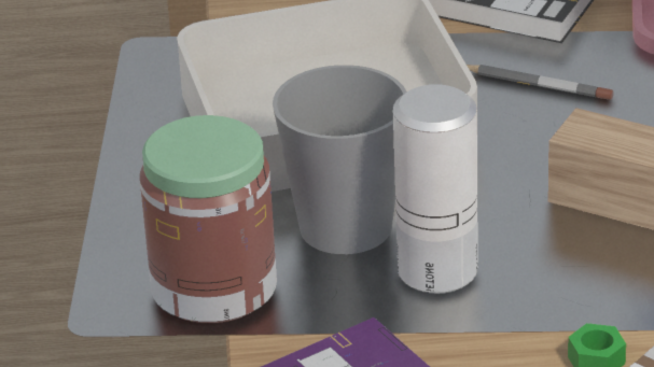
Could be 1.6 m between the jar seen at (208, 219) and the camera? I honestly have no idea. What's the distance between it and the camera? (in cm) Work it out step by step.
True size ≈ 8.1 cm
Edges: (145, 223), (271, 214)
Apparent size = √((271 − 145)² + (223 − 214)²) = 126 px
Focal length ≈ 2520 px
Depth = focal length × true size ÷ apparent size = 2520 × 8.1 ÷ 126 = 162.0 cm
